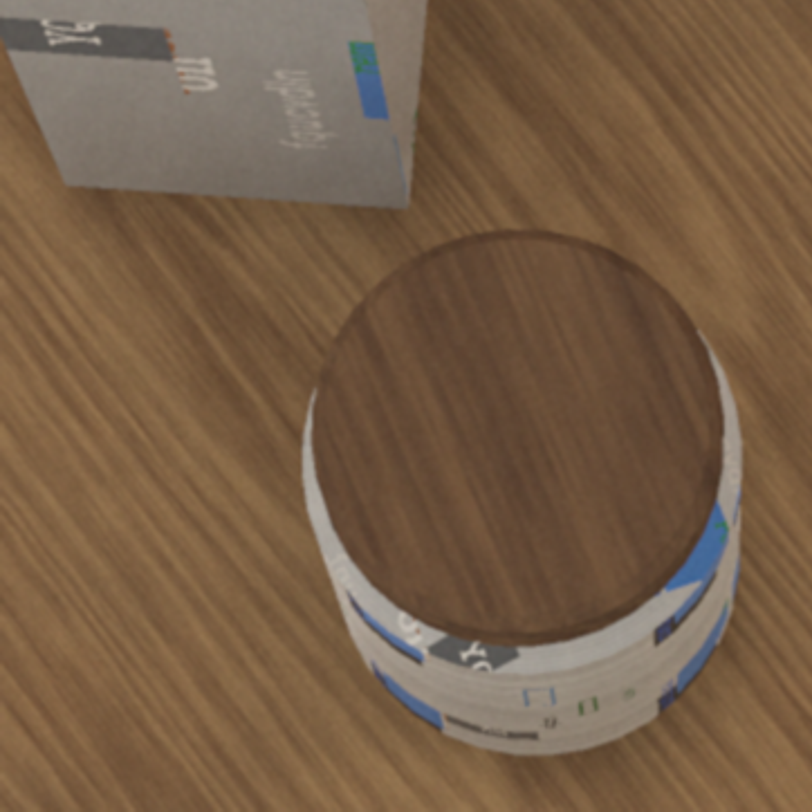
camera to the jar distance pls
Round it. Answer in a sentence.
It's about 74 cm away.

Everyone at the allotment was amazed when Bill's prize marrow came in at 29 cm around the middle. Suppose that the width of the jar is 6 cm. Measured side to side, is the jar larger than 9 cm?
No

